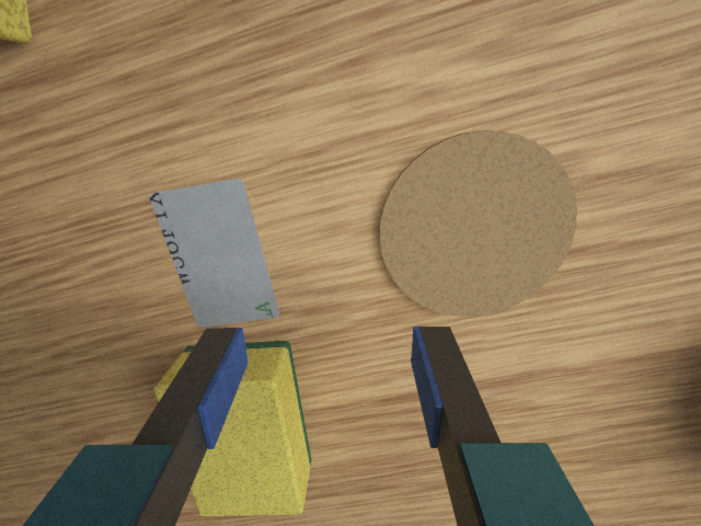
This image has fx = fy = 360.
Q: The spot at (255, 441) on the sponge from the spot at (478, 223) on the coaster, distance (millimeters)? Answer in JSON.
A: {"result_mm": 176}
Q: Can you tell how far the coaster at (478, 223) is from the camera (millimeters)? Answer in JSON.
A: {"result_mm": 193}
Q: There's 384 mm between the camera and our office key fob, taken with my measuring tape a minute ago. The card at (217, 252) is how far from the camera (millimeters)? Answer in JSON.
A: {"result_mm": 210}
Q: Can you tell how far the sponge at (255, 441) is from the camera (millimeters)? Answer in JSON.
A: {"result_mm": 210}
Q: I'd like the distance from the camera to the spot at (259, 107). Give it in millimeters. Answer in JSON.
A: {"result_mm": 180}
